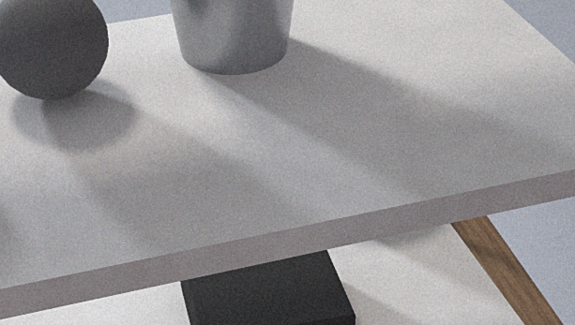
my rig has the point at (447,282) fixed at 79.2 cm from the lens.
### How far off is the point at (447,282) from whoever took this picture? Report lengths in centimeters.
The depth of the point at (447,282) is 79.2 cm.

